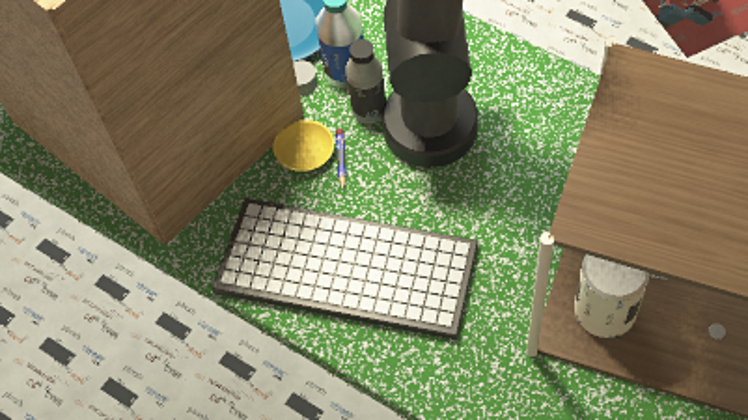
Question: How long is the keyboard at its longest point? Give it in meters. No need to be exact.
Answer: 0.3

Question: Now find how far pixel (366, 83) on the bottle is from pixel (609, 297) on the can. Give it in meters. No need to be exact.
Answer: 0.42

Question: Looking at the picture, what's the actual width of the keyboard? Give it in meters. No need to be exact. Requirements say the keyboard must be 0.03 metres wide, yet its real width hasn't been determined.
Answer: 0.13

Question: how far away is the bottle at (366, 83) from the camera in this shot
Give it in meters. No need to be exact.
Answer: 1.36

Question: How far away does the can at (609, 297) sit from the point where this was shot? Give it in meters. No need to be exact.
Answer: 1.17

